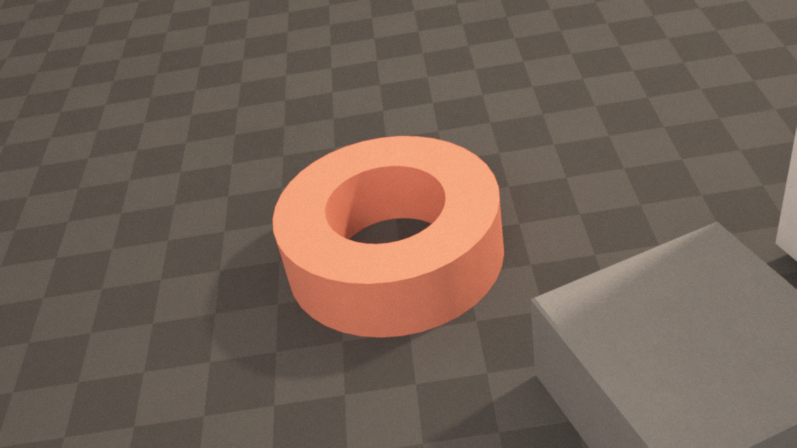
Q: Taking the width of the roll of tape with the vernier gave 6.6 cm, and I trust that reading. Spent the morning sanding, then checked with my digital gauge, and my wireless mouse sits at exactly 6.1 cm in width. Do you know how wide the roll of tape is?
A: 6.6 cm
